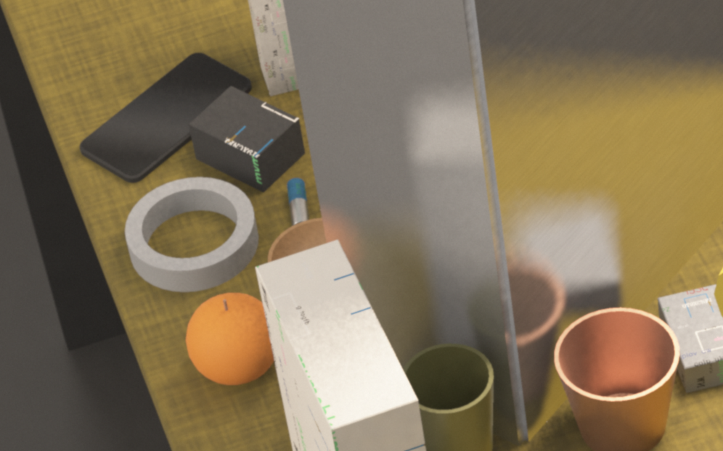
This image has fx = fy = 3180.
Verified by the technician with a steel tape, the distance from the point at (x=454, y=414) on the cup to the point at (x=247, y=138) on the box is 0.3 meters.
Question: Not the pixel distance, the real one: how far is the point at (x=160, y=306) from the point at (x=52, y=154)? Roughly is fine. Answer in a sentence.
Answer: I get 0.6 meters.

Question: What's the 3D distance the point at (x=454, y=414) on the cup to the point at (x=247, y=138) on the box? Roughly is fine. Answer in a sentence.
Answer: I get 0.3 meters.

